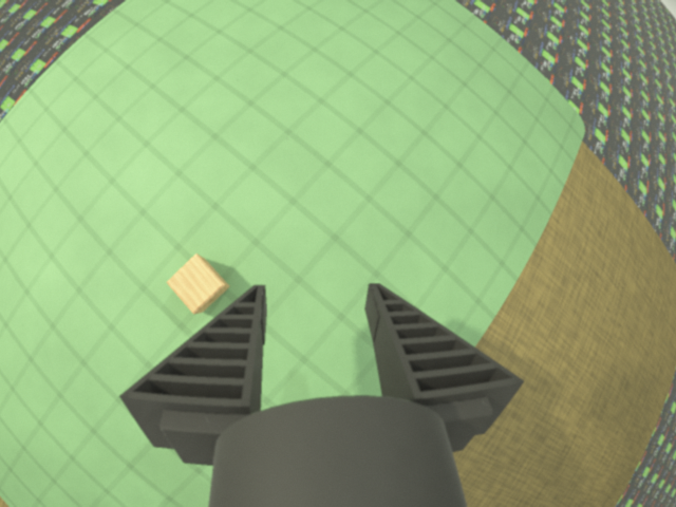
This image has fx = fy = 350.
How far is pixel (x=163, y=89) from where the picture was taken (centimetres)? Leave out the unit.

19.3

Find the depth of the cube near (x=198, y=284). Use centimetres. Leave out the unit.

16.2

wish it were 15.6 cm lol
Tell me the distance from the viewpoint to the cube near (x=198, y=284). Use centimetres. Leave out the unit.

16.2

